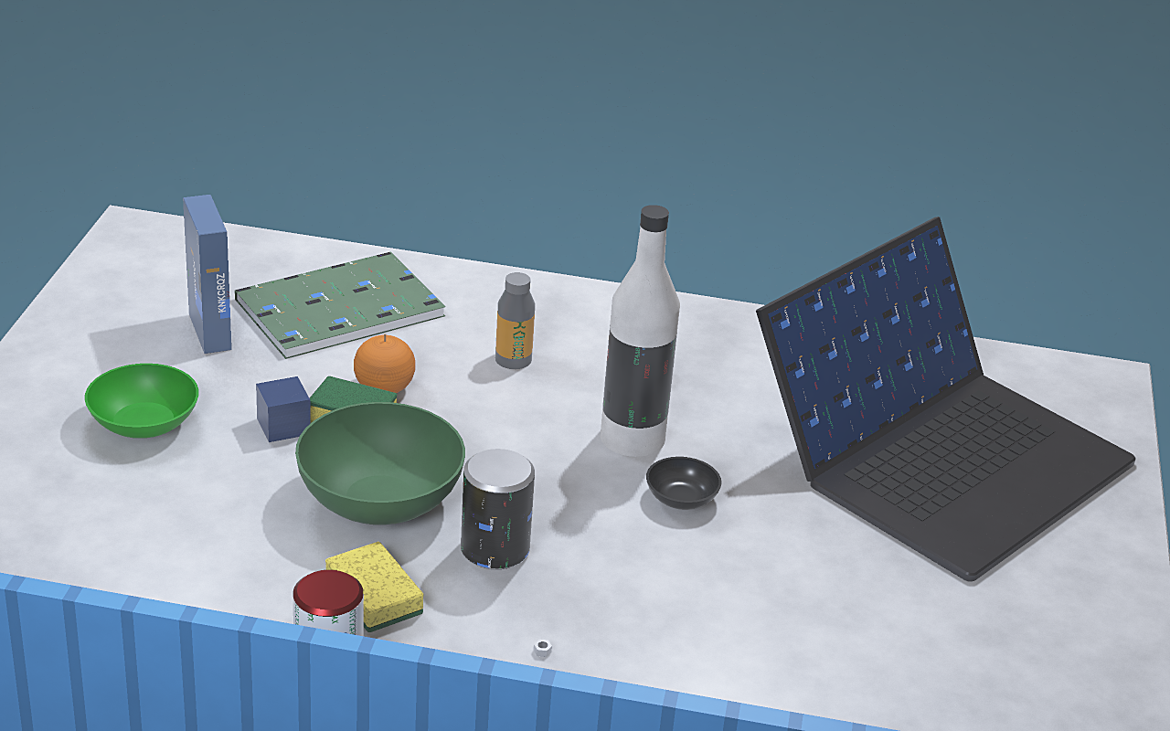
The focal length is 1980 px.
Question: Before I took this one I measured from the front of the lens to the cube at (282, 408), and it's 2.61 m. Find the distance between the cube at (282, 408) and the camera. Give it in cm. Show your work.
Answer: Depth ≈ 261.0 cm (as stated)
So the depth is 261.0 cm.
